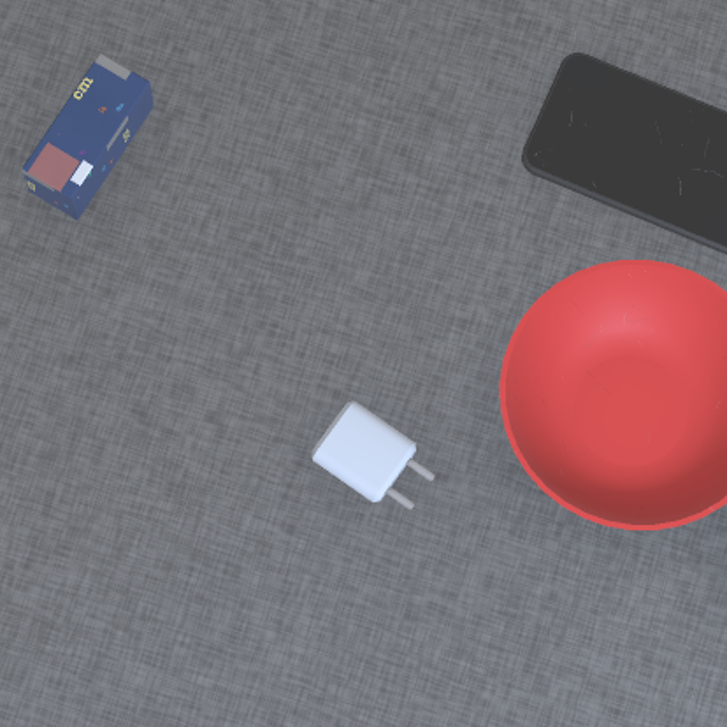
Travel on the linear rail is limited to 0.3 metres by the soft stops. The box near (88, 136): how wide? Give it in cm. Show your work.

Depth ≈ 145.6 cm
Edge pixels: (58, 116), (118, 156)
Apparent size = √((118 − 58)² + (156 − 116)²) = 72 px
Focal length ≈ 2700 px
Actual size = depth × apparent size ÷ focal length = 145.6 × 72 ÷ 2700 = 3.9 cm
